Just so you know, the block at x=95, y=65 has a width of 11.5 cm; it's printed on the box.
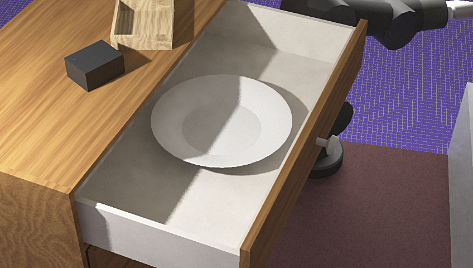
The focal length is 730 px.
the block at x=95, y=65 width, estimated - 11.5 cm
